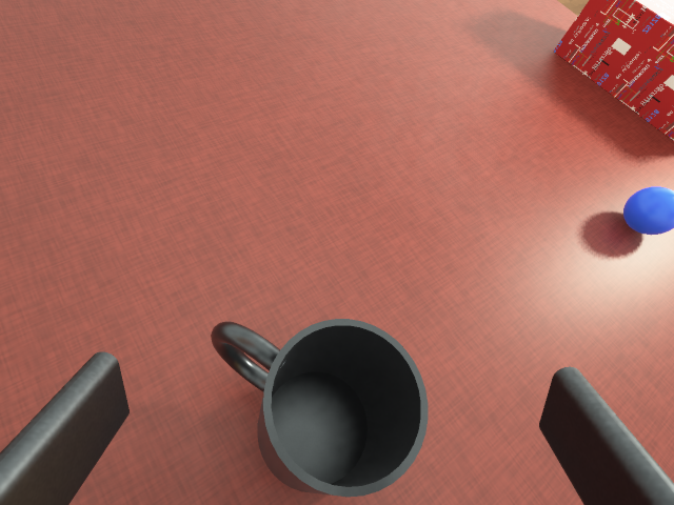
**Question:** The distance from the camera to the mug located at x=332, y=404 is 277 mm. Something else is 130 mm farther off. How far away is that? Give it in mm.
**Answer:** 407 mm

